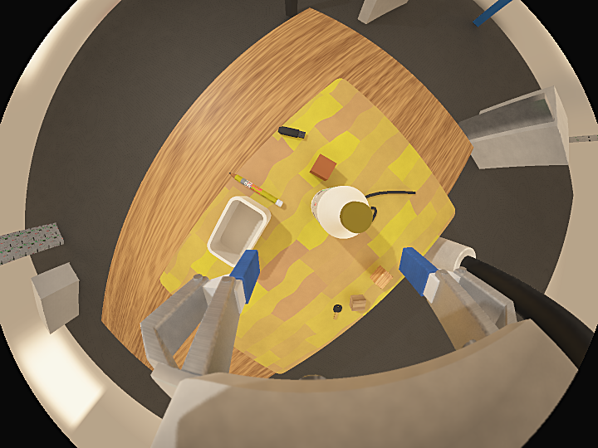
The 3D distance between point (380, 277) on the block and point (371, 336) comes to 122.5 centimetres.
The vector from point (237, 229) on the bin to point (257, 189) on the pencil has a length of 8.2 centimetres.
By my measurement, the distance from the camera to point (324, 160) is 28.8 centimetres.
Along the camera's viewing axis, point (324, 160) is 28.8 centimetres out.
